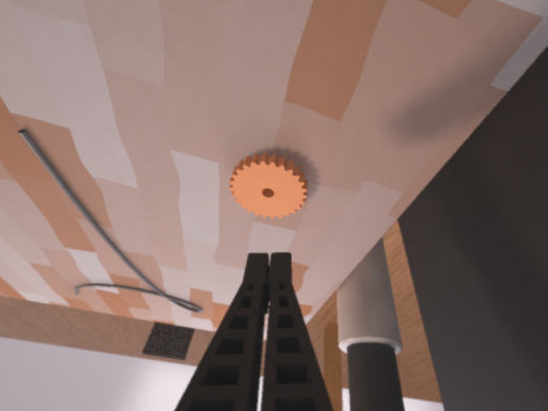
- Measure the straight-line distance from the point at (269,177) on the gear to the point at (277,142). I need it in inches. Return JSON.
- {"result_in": 0.9}
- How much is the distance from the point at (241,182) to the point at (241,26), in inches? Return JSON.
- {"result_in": 3.4}
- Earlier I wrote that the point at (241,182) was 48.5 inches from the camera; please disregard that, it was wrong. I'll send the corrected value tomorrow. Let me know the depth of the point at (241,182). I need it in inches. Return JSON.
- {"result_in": 6.9}
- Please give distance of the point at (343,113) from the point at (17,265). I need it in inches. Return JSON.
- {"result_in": 16.7}
